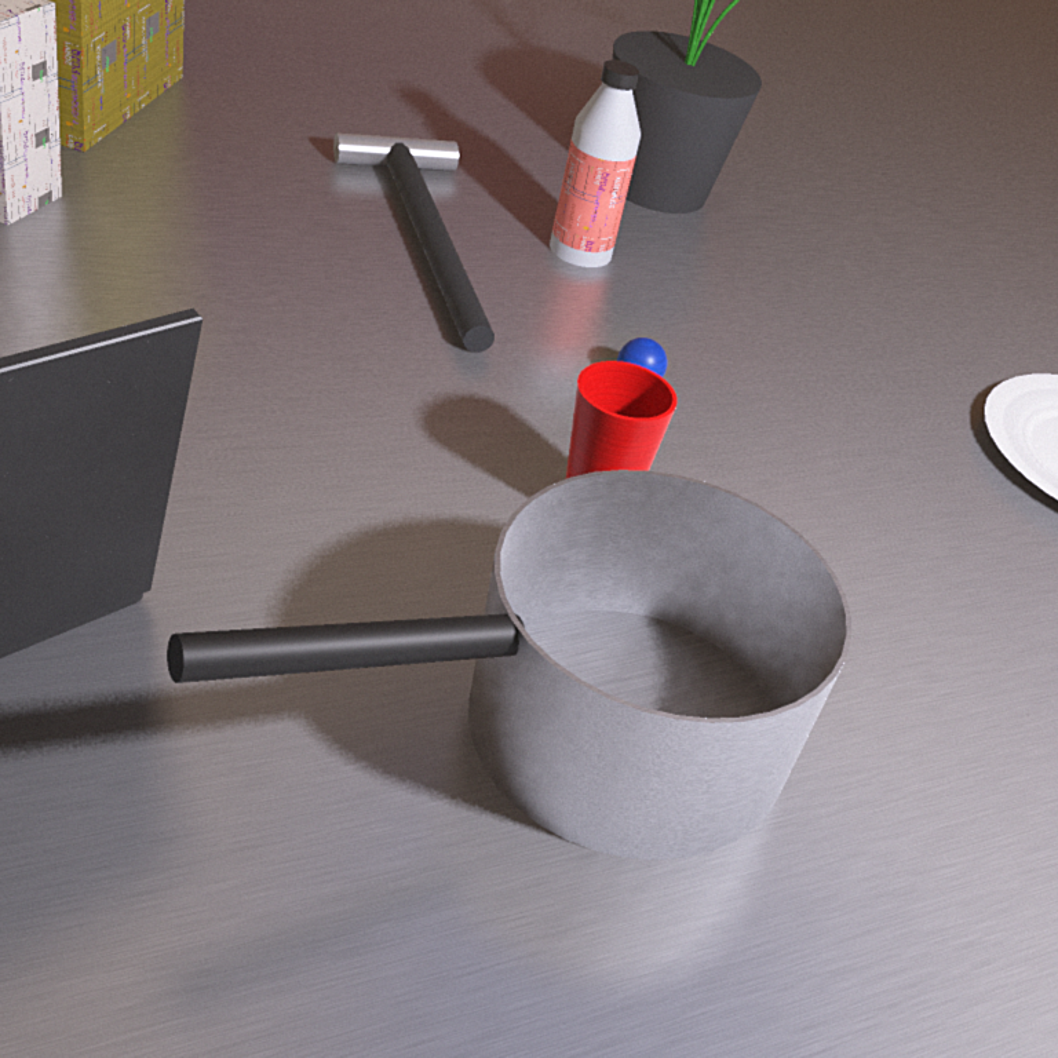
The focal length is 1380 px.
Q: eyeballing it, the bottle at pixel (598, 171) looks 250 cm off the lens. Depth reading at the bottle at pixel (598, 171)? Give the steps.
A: Real size ≈ 18.0 cm
Edges: (578, 265), (622, 60)
Apparent size = √((622 - 578)² + (265 - 60)²) = 210 px
Distance = focal length · real size / apparent size = 1380 · 18.0 / 210 = 118.3 cm
